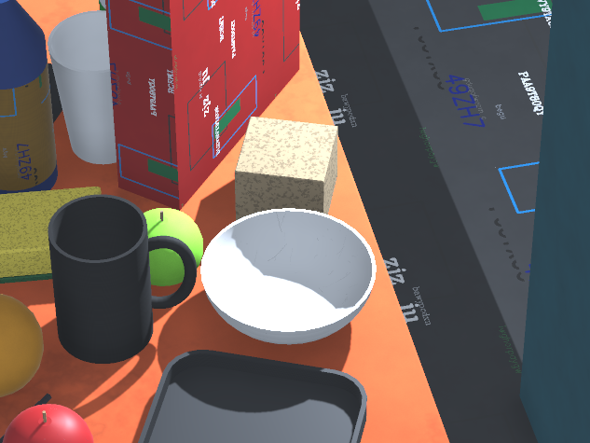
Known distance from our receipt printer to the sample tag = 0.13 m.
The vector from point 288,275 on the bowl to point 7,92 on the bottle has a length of 0.3 m.
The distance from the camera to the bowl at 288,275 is 2.1 m.
